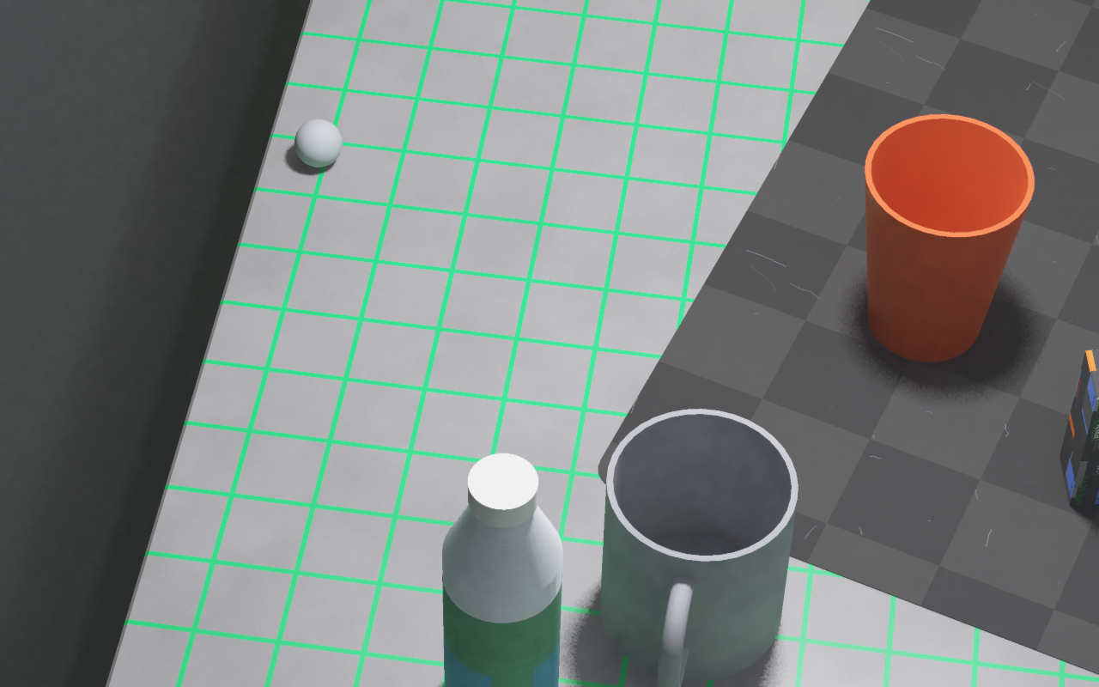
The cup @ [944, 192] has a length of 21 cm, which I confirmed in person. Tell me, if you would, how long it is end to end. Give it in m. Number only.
0.21

